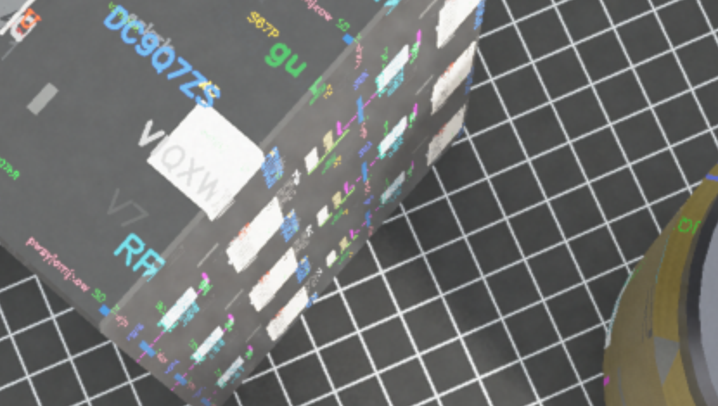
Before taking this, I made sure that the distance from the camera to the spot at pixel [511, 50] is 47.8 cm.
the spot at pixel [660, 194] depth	47.1 cm
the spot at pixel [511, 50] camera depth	47.8 cm
